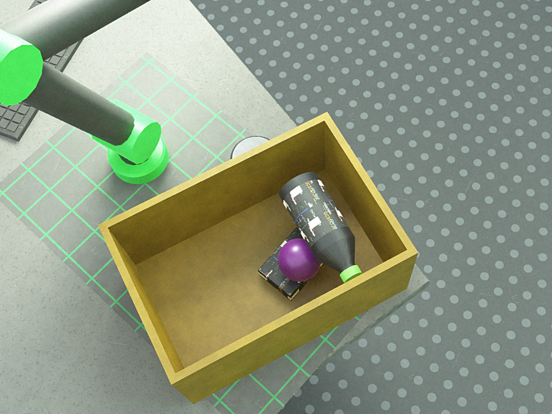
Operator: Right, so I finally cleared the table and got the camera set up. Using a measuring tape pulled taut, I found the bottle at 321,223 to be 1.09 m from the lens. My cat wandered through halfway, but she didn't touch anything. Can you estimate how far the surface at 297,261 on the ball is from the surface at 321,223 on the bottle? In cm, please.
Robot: Around 7.2 cm
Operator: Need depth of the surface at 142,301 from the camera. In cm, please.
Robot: Around 104.7 cm
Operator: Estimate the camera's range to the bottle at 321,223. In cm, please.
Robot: 109 cm
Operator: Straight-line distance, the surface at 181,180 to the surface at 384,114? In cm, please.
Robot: Around 109.5 cm
